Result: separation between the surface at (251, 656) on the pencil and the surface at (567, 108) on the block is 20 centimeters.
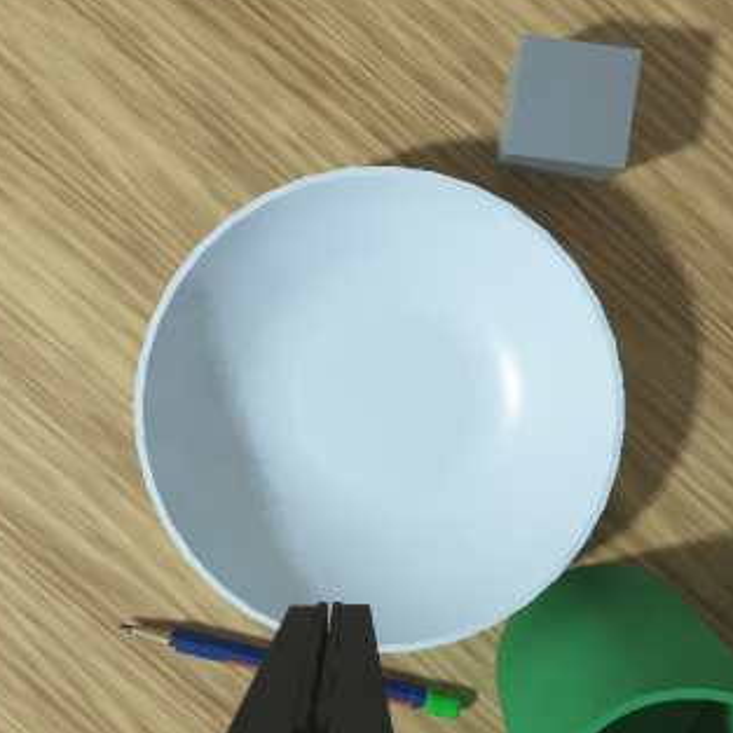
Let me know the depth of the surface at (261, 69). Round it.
28 centimeters.
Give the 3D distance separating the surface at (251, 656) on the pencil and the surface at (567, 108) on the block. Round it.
20 centimeters, as you mentioned.
